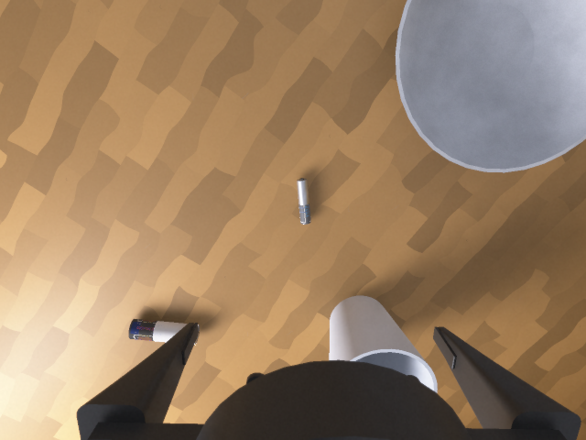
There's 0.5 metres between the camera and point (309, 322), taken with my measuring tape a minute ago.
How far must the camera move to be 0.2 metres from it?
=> Going by the figure you gave, it's 0.3 metres.
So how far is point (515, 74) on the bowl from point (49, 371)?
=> 0.71 metres
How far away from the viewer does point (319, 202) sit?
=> The camera is 0.45 metres from point (319, 202).
